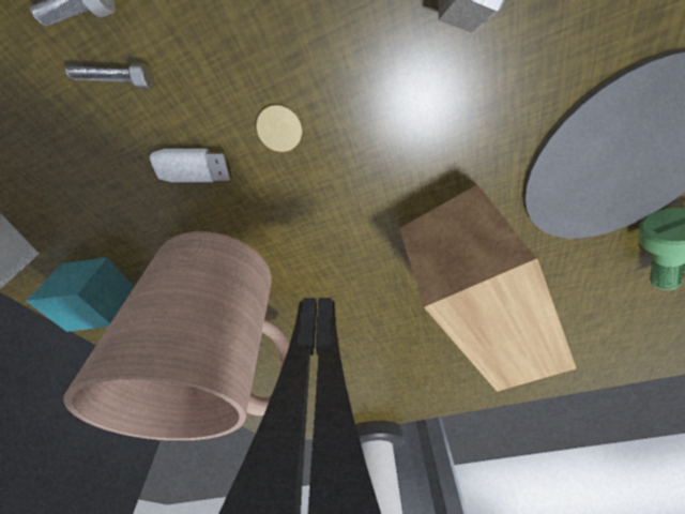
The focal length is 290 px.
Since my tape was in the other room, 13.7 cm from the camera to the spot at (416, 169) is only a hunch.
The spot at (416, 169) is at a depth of 16.1 cm.
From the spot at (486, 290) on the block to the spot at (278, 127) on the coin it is 12.5 cm.
